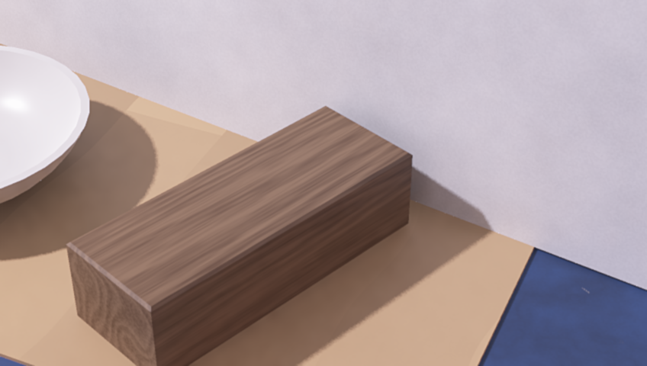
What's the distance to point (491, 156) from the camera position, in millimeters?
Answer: 382
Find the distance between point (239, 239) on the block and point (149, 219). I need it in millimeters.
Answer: 28
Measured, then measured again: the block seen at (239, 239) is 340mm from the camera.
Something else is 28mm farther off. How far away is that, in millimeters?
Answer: 368
